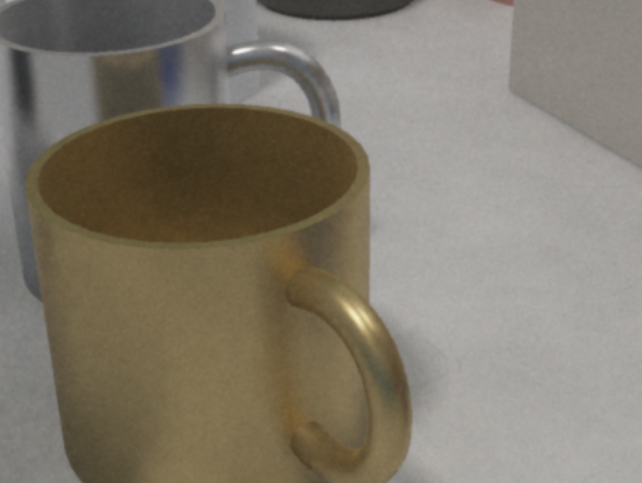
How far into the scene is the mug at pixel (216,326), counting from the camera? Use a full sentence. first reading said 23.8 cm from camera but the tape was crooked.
The camera depth at the mug at pixel (216,326) is 27.5 cm.
